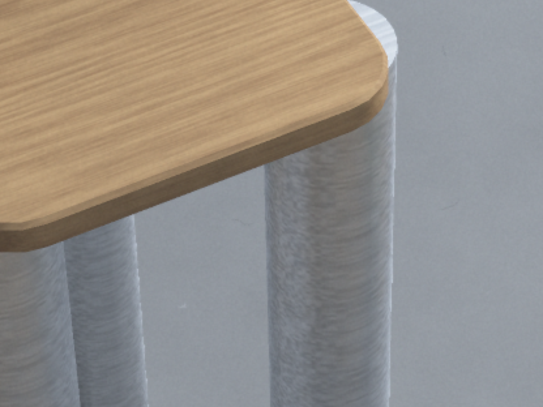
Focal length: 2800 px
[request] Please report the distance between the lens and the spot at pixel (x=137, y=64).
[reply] 53.6 centimeters.
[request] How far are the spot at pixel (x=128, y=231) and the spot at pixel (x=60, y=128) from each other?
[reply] Just about 23.3 centimeters.
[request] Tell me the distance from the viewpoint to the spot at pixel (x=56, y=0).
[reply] Roughly 54.9 centimeters.
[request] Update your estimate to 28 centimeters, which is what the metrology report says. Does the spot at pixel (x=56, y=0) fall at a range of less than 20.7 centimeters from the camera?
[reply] Nope
